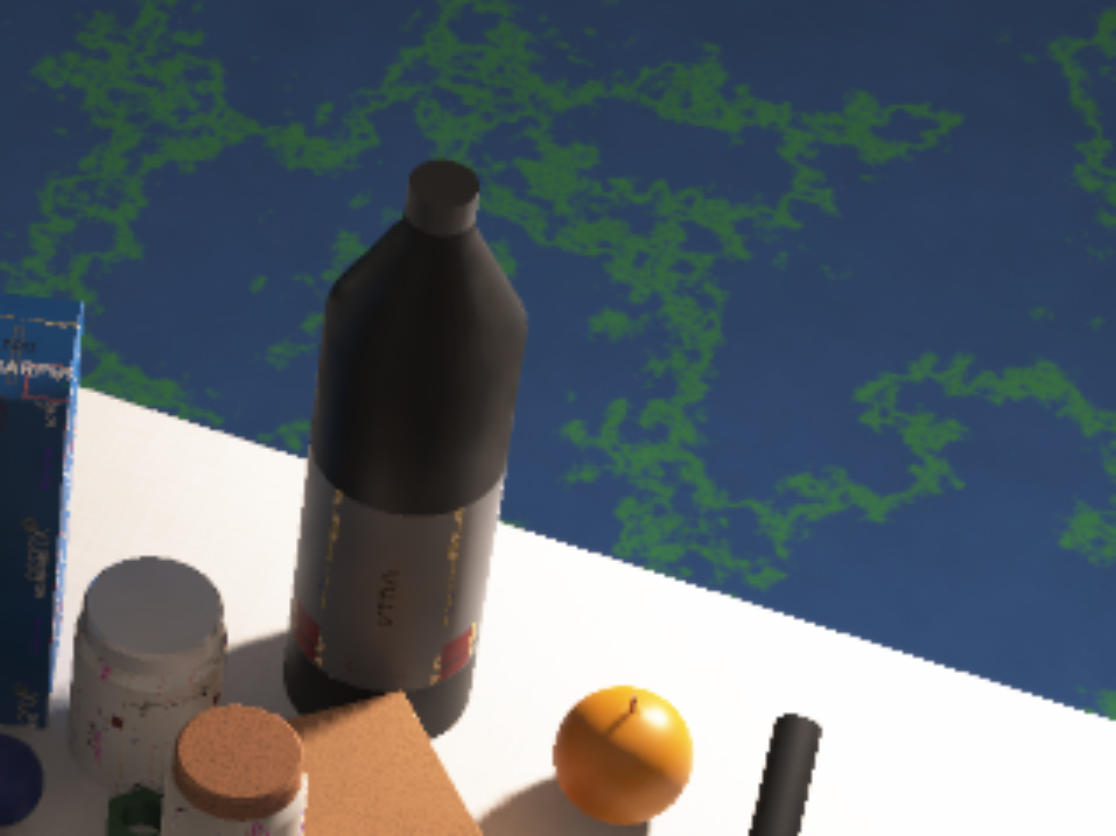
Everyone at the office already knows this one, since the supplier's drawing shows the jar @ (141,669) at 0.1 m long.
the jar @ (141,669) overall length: 0.1 m
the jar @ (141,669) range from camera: 2.2 m
